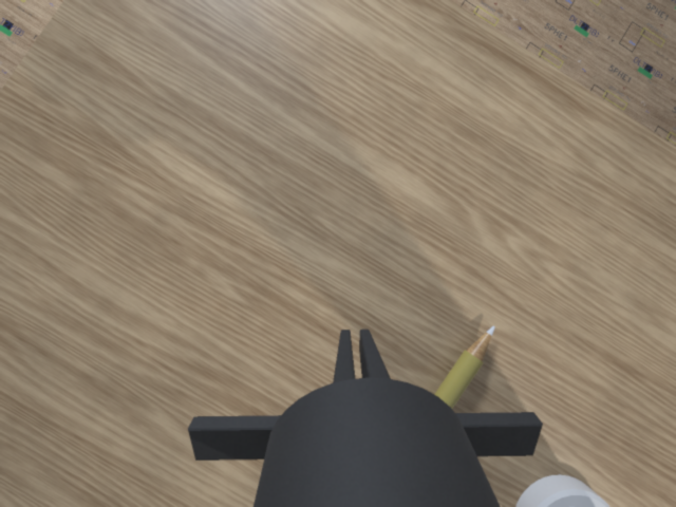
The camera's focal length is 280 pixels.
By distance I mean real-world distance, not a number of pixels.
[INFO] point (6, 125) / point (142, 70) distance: 13.4 cm
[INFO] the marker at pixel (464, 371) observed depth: 25.7 cm
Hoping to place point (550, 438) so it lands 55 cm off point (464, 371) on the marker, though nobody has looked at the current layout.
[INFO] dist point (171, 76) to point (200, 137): 6.5 cm
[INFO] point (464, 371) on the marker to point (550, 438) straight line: 12 cm
